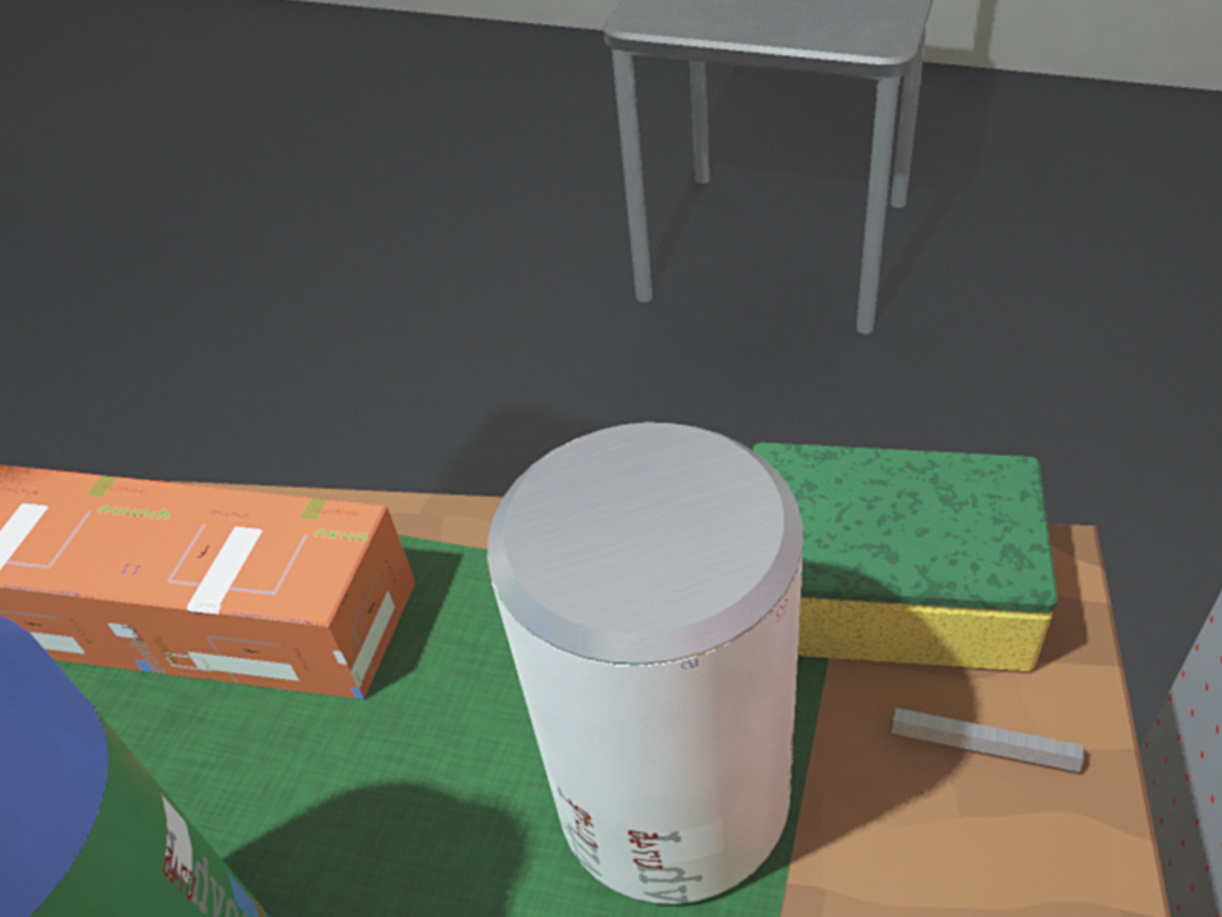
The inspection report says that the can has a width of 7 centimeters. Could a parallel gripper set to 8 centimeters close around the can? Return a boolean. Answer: true
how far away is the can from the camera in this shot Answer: approx. 24 centimeters
